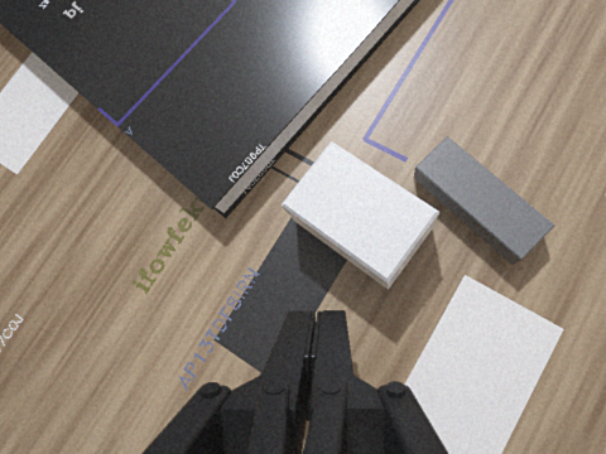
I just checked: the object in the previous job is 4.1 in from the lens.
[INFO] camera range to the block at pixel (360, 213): 5.8 in
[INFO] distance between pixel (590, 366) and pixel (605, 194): 2.6 in
